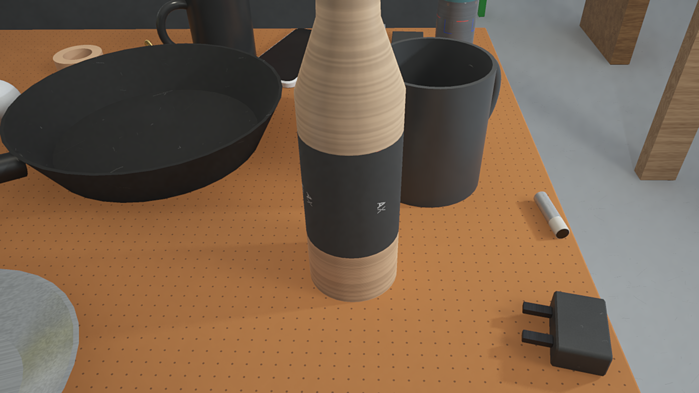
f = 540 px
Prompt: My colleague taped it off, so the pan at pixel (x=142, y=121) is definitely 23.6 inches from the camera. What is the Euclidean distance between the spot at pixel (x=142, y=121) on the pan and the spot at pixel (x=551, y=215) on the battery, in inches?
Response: about 17.1 inches

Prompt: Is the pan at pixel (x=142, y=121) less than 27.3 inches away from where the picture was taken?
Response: yes

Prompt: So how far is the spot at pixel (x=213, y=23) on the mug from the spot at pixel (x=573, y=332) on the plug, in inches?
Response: about 21.1 inches

